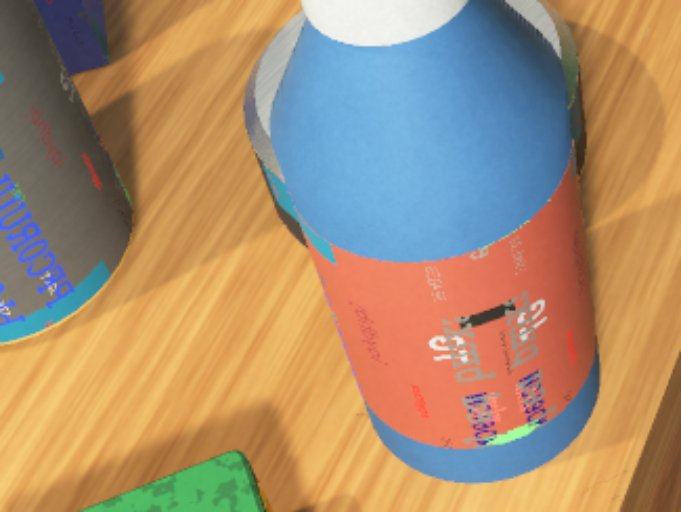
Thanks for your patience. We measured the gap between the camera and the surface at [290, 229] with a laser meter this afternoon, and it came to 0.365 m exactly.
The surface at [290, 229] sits 0.365 m from the camera.
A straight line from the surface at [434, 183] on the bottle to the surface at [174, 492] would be 0.093 m long.
